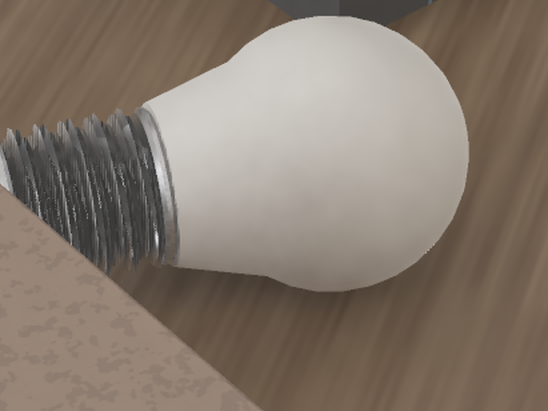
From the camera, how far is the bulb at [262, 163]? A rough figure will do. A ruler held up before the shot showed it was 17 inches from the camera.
17 inches
